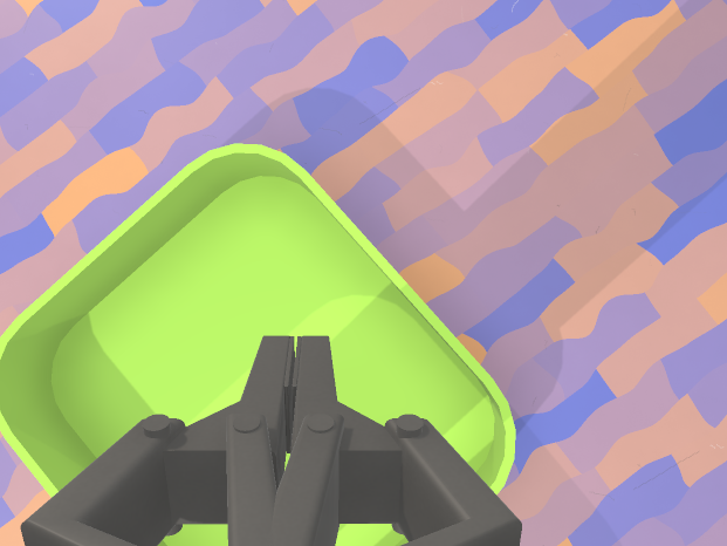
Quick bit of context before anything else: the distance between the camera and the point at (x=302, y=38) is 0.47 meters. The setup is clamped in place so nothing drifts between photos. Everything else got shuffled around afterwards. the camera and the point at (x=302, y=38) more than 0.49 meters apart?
no
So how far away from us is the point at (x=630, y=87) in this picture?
0.45 meters.
